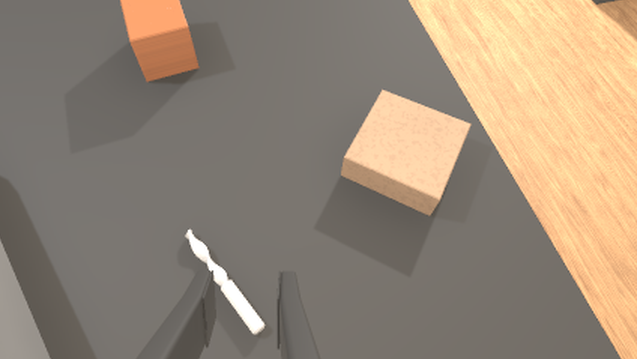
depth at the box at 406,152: 301 mm
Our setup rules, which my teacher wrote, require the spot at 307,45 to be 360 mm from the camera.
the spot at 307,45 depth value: 382 mm
